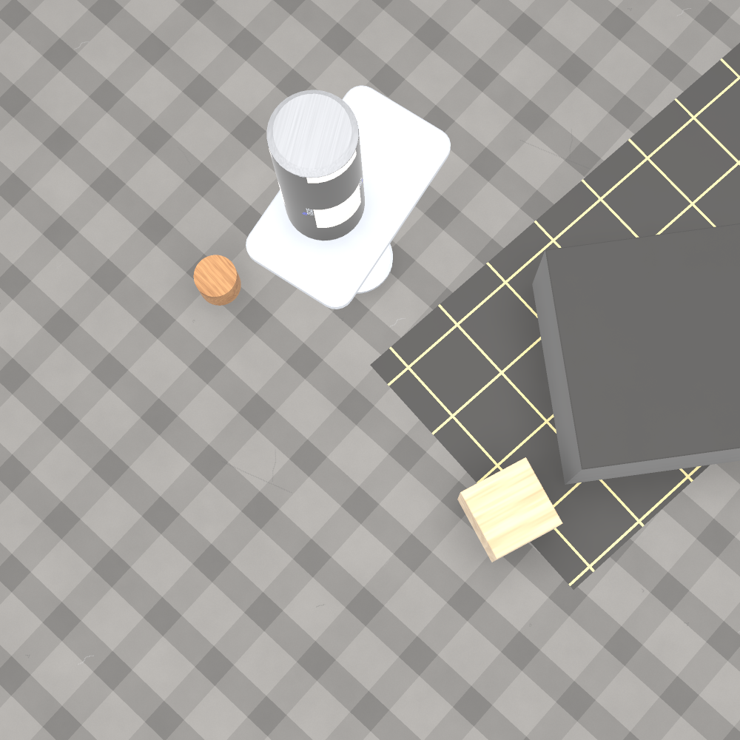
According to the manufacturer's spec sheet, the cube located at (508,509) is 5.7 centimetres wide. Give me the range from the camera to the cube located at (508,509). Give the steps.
Physical size: about 5.7 cm (from the question)
Edges: (474, 528), (544, 490)
Size in the image = sqrt((544 - 474)^2 + (528 - 490)^2) = 80 px
Focal length: about 1330 px
Distance from the camera = focal length * physical size / size in the image = 1330 * 5.7 / 80 = 94.8 cm
